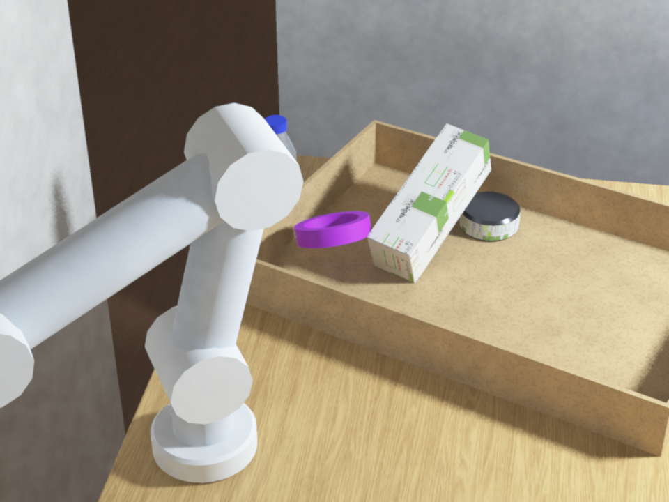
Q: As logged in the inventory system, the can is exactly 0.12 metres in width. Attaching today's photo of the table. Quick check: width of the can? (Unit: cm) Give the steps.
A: Actual span = 12.0 cm (as stated)
So the width is 12.0 cm.
